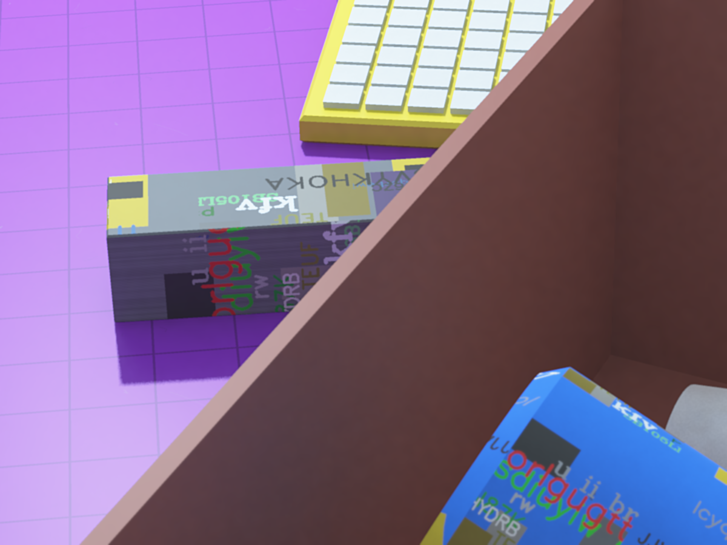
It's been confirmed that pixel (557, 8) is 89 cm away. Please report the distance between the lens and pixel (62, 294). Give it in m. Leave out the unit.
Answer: 0.77
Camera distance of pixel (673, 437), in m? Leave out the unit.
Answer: 0.511
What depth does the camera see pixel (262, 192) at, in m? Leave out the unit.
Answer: 0.757
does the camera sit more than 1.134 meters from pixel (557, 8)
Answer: no
